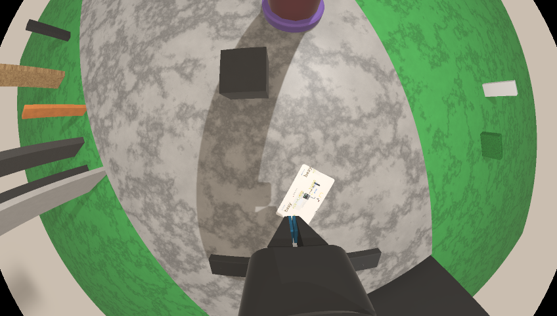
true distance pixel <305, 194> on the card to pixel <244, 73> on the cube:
18.1 cm
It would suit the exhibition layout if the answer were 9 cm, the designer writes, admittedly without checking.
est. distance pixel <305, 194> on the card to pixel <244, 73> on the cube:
18.1 cm
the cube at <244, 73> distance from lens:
18.6 cm
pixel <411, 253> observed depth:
29 cm
